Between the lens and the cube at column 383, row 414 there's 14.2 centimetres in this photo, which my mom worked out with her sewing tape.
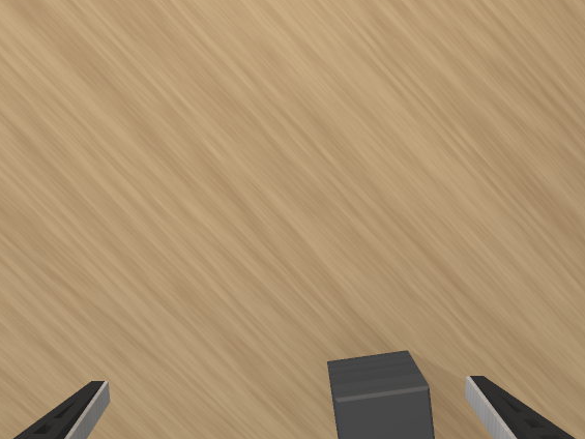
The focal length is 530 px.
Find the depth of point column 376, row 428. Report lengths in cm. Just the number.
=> 14.3
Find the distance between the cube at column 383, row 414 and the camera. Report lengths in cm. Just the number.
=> 14.2
